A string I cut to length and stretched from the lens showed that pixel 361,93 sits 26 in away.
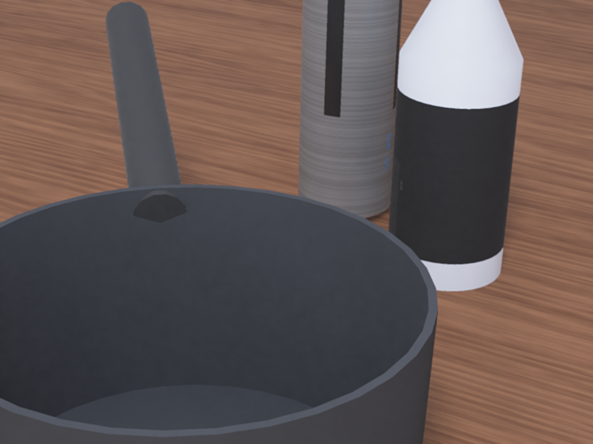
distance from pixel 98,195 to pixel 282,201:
2.9 in
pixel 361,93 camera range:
26 in
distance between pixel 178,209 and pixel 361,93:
7.7 in
